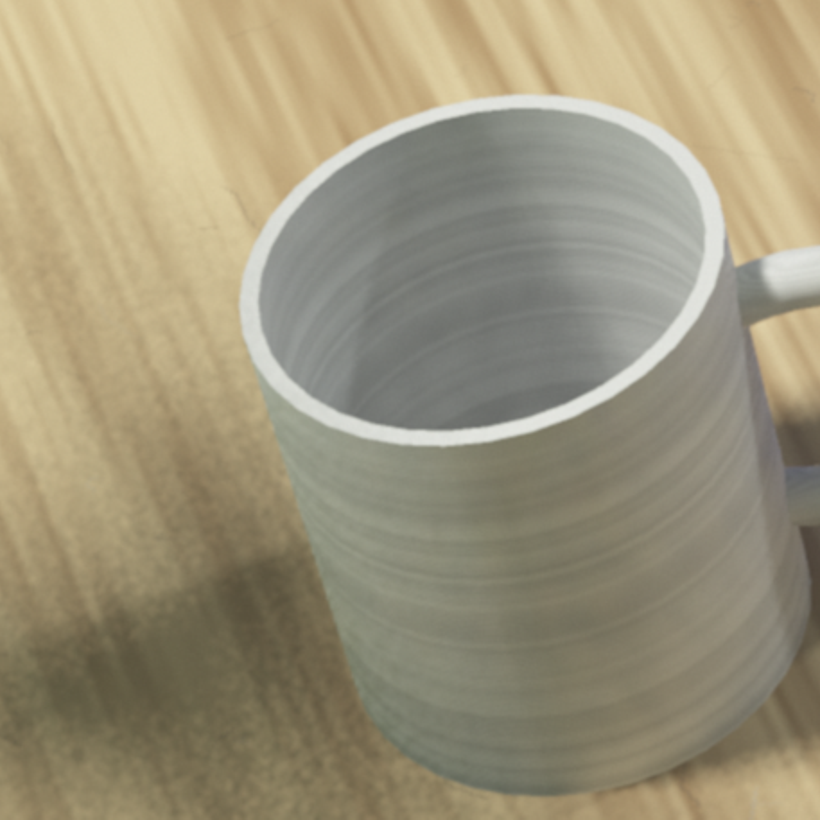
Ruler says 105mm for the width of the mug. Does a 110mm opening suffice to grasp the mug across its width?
Yes
